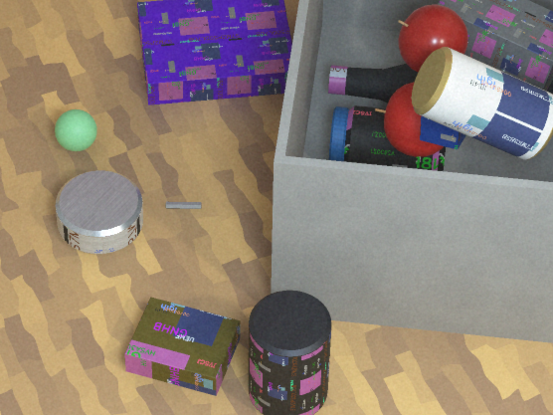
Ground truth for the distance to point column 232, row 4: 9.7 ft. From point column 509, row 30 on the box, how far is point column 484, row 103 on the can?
about 0.9 ft
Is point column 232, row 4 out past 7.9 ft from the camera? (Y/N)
Y
